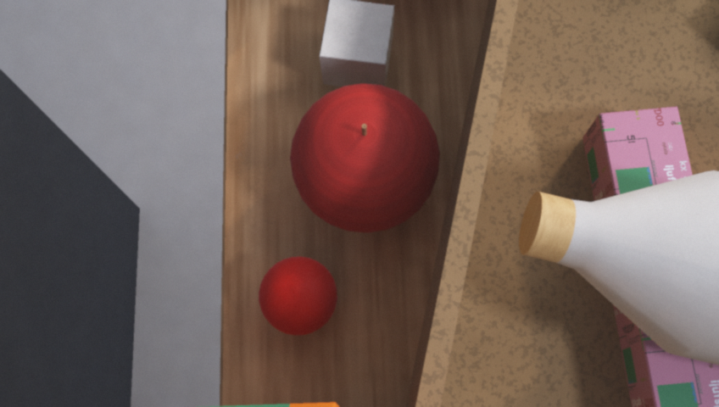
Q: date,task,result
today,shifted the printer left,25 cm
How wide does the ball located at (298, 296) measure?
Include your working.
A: Distance ≈ 42.8 cm
Opposite edges: (259, 296), (337, 296)
Apparent span = 337 - 259 = 78 px
Focal length ≈ 800 px
Actual span = distance × apparent span / focal length = 42.8 × 78 / 800 = 4.2 cm
